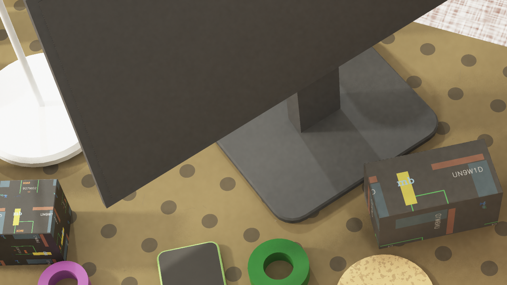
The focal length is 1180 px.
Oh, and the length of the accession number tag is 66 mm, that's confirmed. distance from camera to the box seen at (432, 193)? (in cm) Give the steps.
Actual size ≈ 14.1 cm
Endpoints: (367, 207), (498, 179)
Size in pixels = √((498 - 367)² + (207 - 179)²) = 134 px
Distance from the camera = focal length · actual size / size in pixels = 1180 · 14.1 / 134 = 124.2 cm
